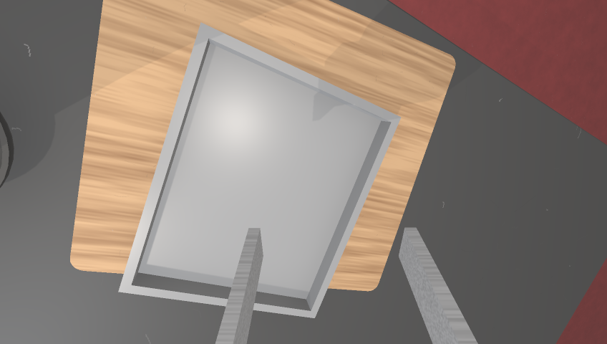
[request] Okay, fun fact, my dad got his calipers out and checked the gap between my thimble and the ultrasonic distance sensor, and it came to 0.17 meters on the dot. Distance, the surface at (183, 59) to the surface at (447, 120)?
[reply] 0.24 meters
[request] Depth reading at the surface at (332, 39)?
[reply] 0.22 meters
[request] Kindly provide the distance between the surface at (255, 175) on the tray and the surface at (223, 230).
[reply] 0.05 meters
